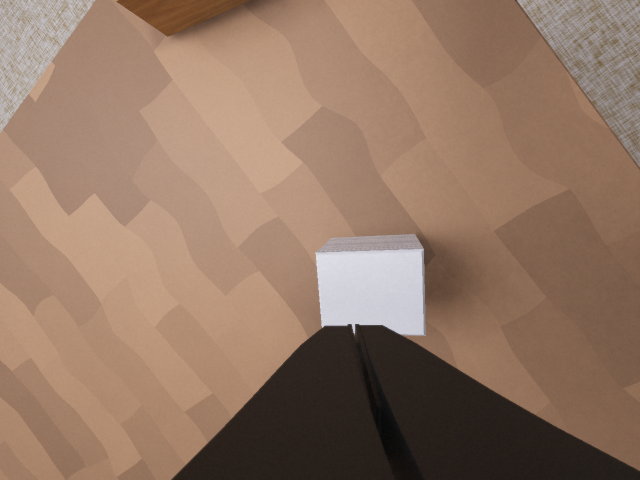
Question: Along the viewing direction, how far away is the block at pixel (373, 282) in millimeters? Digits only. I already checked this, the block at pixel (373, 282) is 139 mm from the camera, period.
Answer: 139

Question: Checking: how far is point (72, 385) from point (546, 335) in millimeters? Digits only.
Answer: 354

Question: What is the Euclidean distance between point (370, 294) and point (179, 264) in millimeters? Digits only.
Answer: 142

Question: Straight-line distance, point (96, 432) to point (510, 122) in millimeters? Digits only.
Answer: 381

